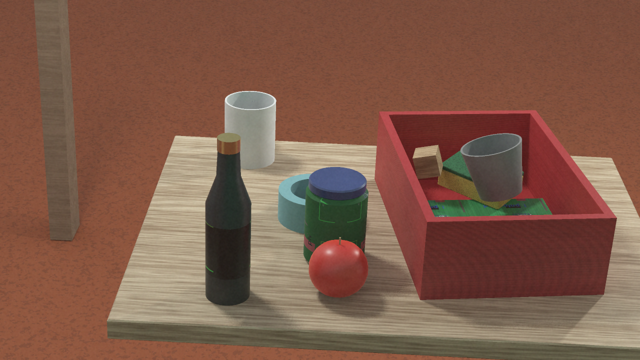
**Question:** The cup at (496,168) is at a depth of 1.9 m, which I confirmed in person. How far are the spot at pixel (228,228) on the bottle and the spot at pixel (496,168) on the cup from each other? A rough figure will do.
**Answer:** about 0.5 m

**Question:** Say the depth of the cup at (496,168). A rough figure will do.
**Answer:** 1.9 m

